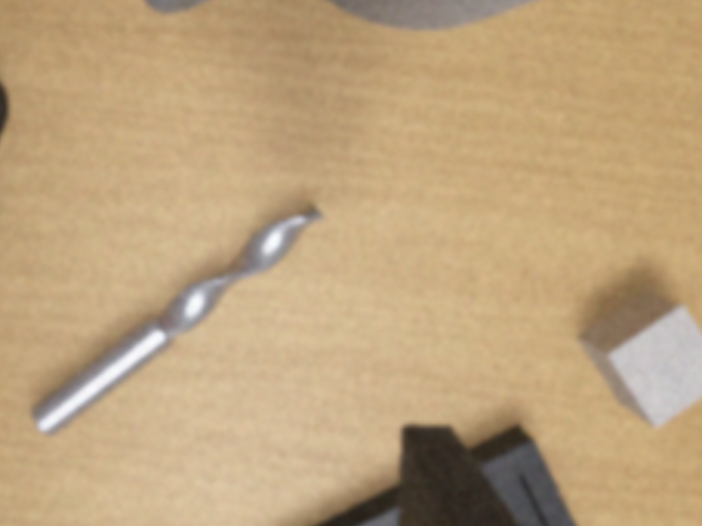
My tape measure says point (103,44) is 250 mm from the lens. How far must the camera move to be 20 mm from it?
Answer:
Going by the figure you gave, it's 230 mm.
